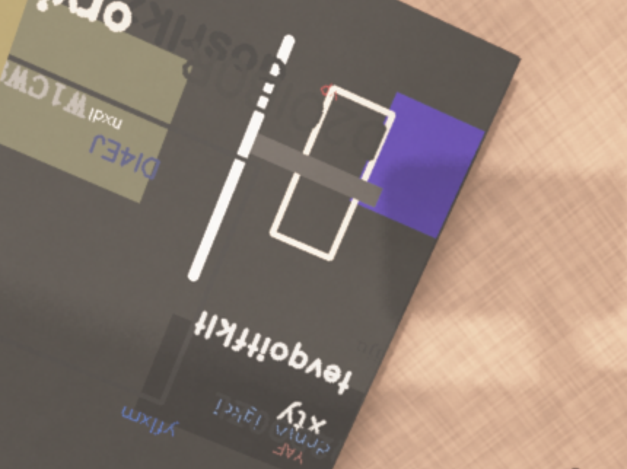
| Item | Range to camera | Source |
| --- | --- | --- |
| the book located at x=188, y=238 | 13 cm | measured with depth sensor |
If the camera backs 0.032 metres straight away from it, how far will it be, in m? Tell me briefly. It works out to 0.162 metres.
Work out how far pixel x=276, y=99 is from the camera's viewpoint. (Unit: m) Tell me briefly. It's 0.125 metres away.
